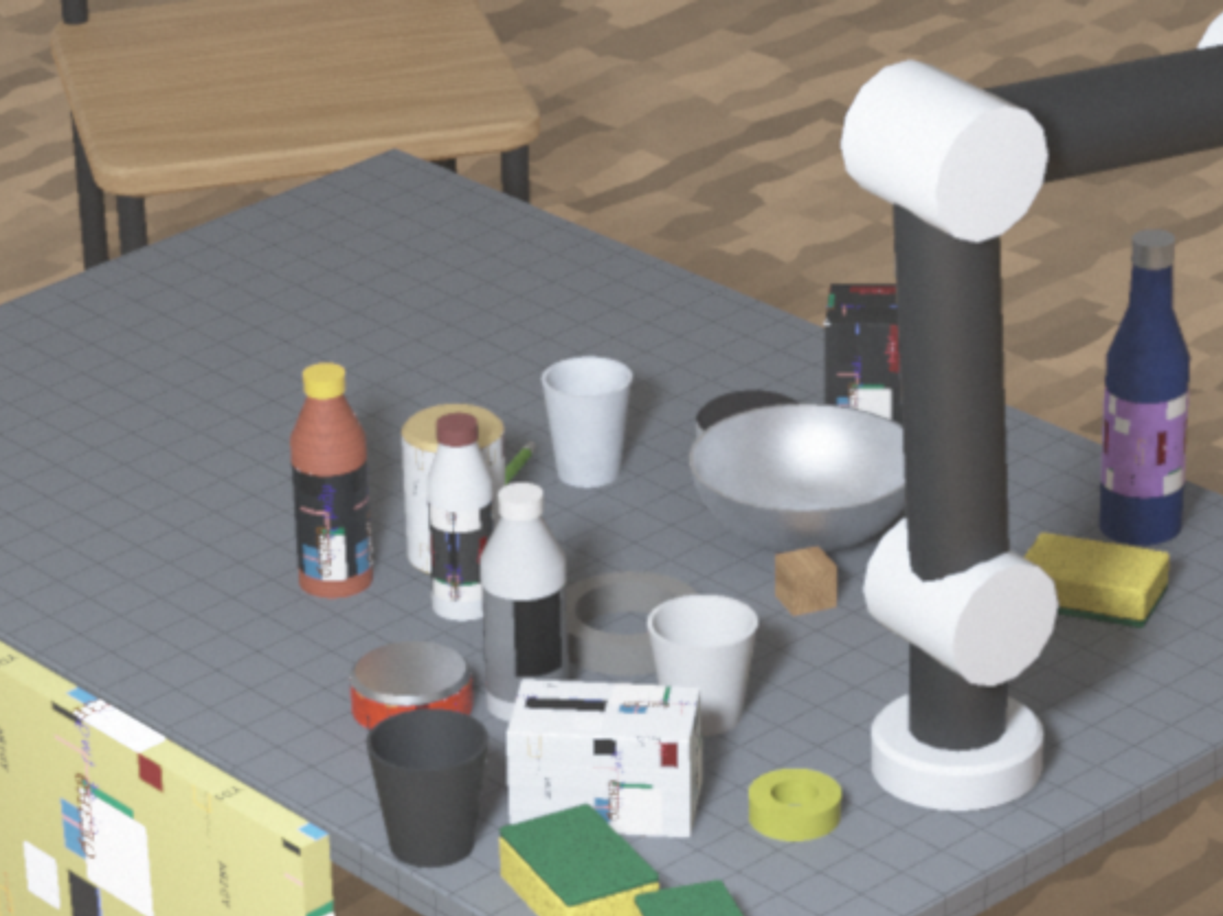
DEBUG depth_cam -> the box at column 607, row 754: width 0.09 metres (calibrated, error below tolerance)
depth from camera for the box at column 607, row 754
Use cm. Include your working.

True size ≈ 9.0 cm (from the question)
Opposite edges: (601, 813), (607, 684)
Size in pixels = √((607 - 601)² + (813 - 684)²) = 129 px
Focal length ≈ 4580 px
Distance = focal length · true size / size in pixels = 4580 · 9.0 / 129 = 319.5 cm
